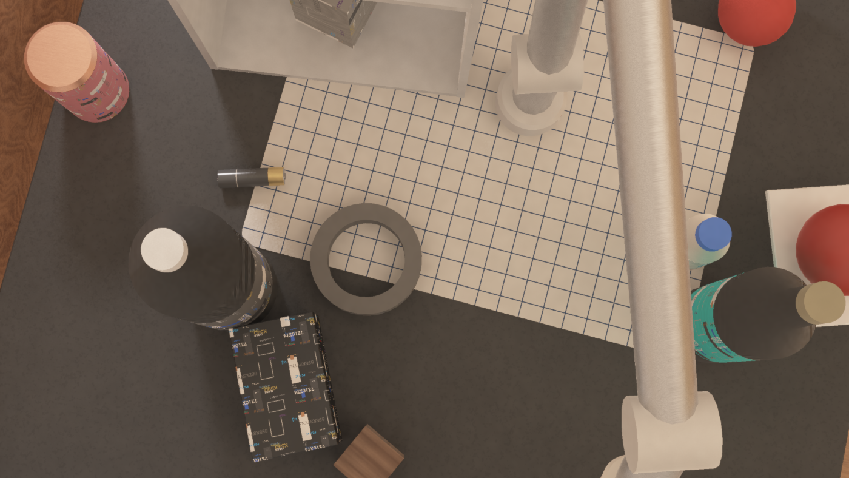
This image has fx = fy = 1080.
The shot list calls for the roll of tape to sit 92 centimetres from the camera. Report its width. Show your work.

Depth ≈ 105.0 cm
Opposite edges: (326, 219), (406, 298)
Apparent span = √((406 − 326)² + (298 − 219)²) = 112 px
Physical span = depth × apparent span ÷ focal length = 105.0 × 112 ÷ 1080 = 10.9 cm
